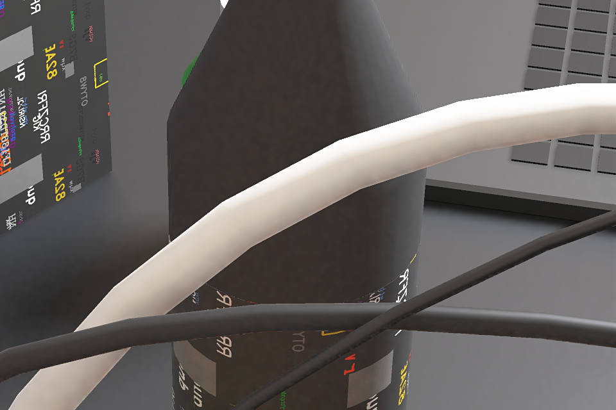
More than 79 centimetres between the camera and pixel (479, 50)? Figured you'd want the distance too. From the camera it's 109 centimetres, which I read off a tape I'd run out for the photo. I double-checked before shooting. yes
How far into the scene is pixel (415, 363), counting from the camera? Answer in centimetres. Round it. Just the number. 90
